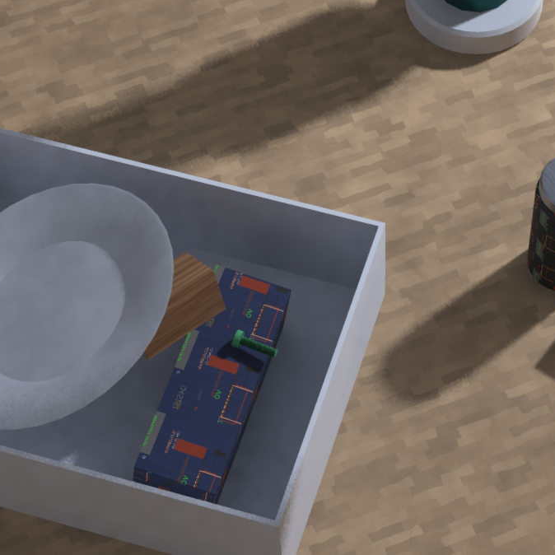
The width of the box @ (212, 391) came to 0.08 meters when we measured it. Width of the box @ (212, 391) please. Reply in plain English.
0.08 meters

